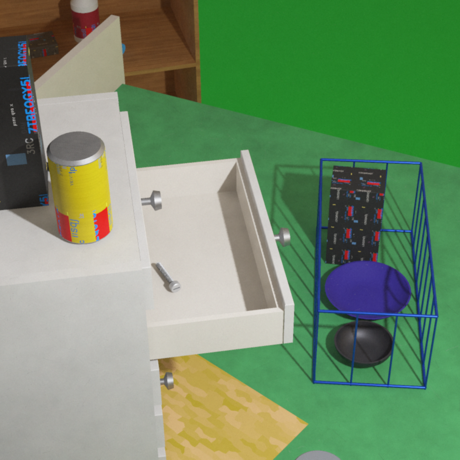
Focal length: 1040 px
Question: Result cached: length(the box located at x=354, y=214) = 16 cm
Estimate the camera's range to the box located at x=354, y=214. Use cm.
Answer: 165

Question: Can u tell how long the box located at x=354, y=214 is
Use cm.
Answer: 16

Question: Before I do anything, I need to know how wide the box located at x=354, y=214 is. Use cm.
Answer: 8

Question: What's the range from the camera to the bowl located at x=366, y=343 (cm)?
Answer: 158

